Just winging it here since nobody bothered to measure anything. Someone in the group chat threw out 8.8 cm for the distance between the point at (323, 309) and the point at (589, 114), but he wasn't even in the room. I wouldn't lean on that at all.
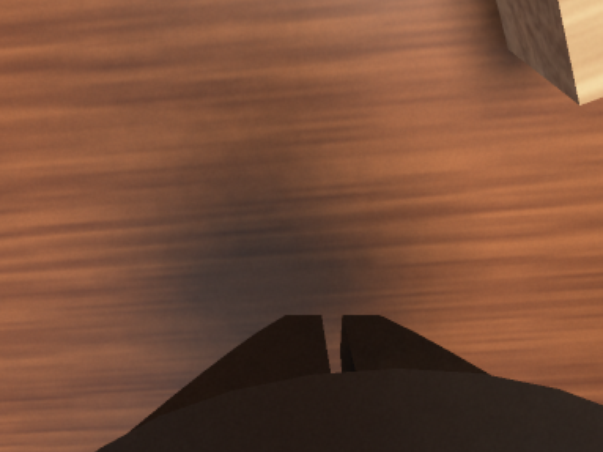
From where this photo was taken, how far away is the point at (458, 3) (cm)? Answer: Somewhere near 15.9 centimetres.
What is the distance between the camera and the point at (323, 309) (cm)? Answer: Roughly 20.4 centimetres.
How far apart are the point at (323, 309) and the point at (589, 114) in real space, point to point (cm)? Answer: Around 9.6 centimetres.
